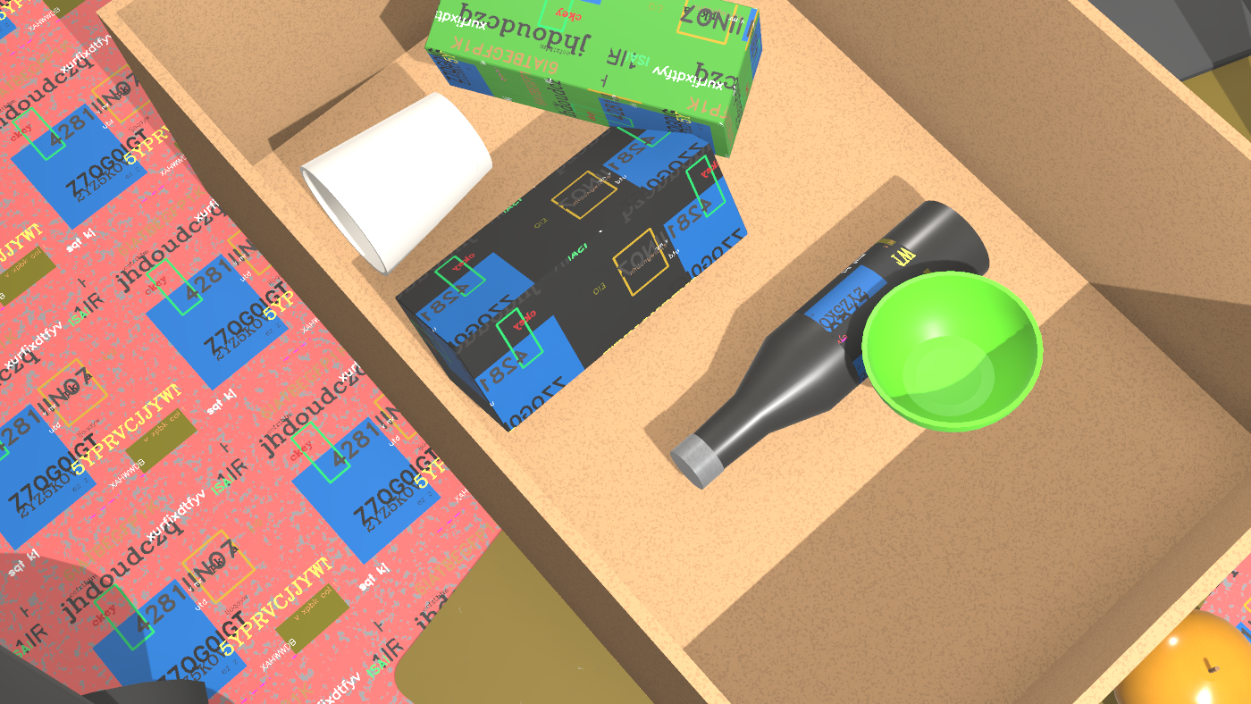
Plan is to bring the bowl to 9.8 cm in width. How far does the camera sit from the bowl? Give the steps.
Real size ≈ 10.1 cm
Endpoints: (874, 389), (1030, 311)
Apparent size = √((1030 - 874)² + (389 - 311)²) = 174 px
Focal length ≈ 1500 px
Depth = focal length · real size / apparent size = 1500 · 10.1 / 174 = 87.1 cm
